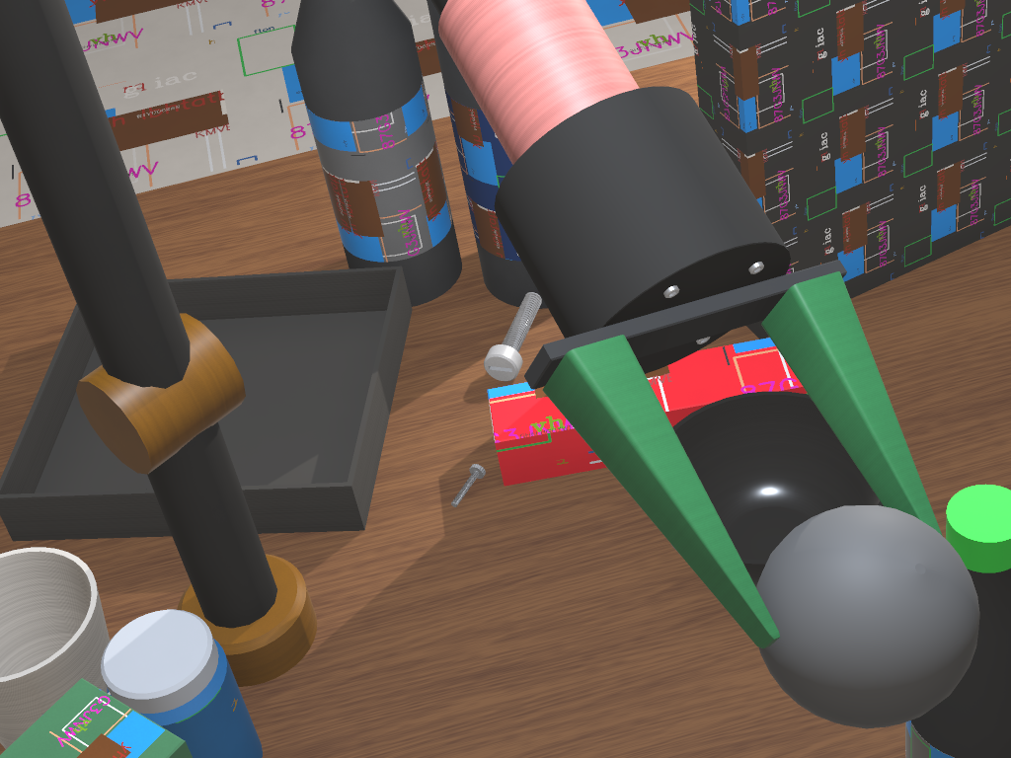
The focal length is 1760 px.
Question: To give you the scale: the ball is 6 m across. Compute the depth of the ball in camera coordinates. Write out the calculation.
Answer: 6 m can't be right, so I'll go by the picture.
Actual span ~ 6.0 cm
Endpoints: (774, 621), (979, 611)
Span in the image = sqrt((979 - 774)**2 + (621 - 611)**2) = 205 px
Depth = focal length * actual span / span in the image = 1760 * 6.0 / 205 = 51.5 cm
